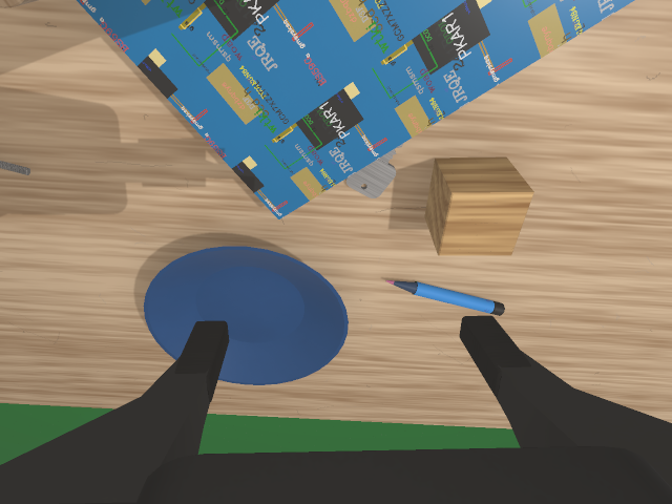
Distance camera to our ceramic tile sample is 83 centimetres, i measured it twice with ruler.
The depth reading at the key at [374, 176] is 27 centimetres.
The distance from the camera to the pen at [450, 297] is 33 centimetres.
